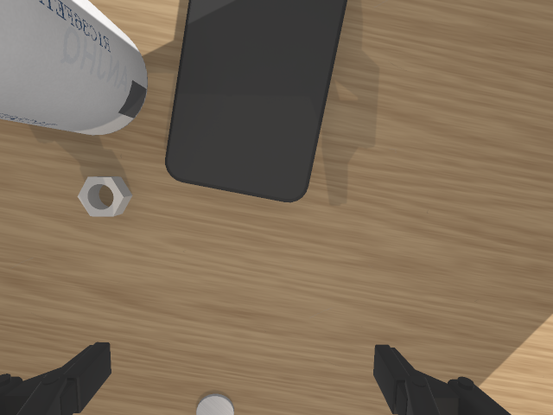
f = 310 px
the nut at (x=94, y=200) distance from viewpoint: 157 mm.
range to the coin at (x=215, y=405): 176 mm.
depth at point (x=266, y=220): 165 mm.
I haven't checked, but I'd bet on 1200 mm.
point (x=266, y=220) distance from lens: 165 mm.
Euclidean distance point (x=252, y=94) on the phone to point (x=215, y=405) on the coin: 169 mm.
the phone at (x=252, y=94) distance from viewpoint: 149 mm.
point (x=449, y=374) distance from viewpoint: 178 mm.
